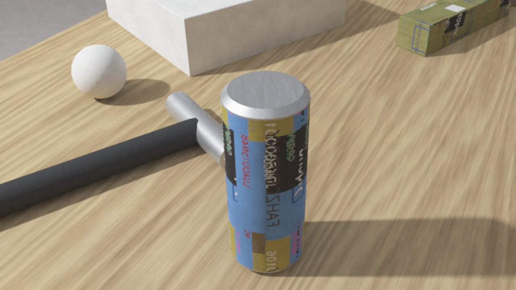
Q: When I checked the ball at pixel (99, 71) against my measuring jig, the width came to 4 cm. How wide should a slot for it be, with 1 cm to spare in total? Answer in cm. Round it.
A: 5 cm
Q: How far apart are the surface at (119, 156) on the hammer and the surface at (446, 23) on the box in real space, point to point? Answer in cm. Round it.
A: 31 cm
